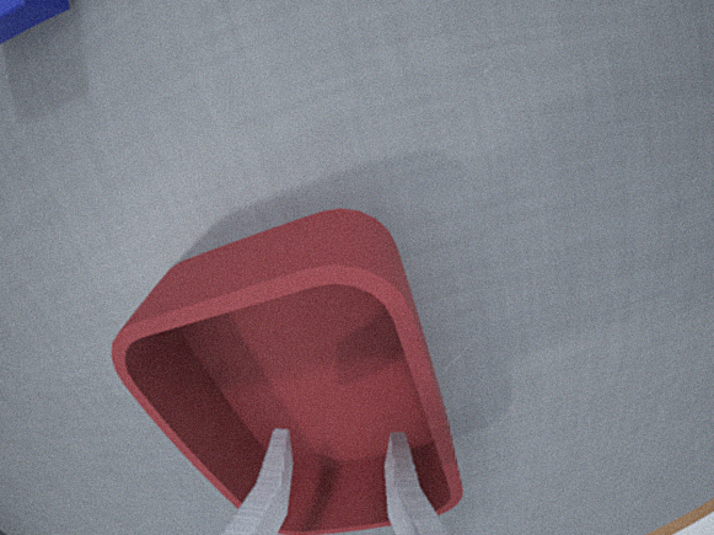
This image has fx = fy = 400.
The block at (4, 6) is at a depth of 0.054 metres.
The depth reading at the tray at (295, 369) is 0.124 metres.
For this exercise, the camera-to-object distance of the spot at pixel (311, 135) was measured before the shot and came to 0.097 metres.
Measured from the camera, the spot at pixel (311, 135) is 0.097 metres away.
